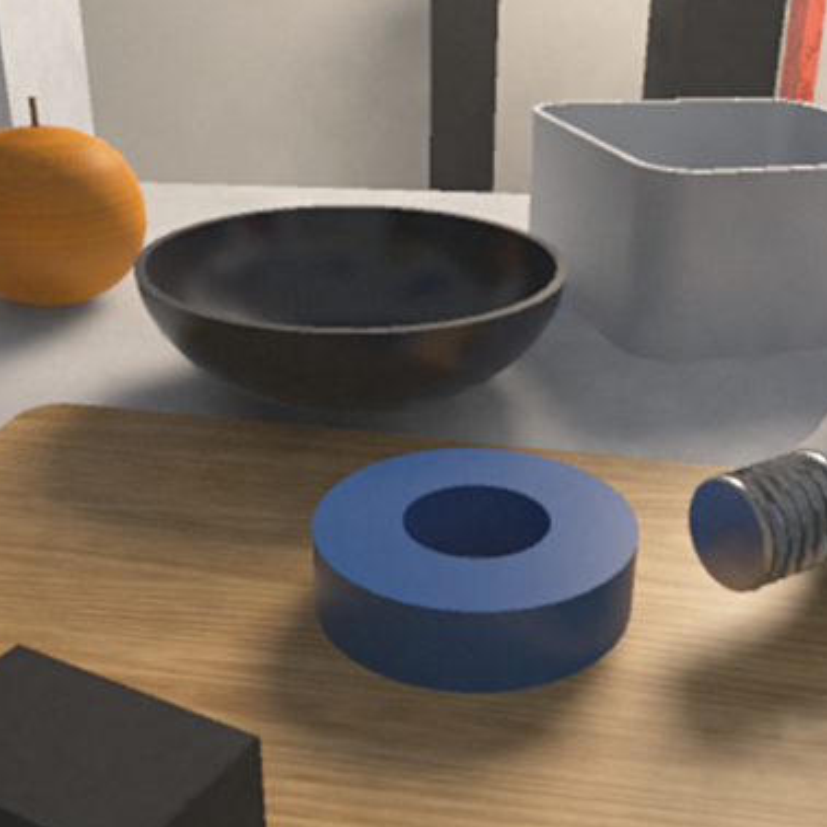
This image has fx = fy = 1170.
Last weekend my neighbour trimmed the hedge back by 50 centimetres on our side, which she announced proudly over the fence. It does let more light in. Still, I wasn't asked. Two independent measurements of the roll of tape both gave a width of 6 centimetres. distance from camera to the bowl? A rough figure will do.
38 centimetres.
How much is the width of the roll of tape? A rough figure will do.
6 centimetres.
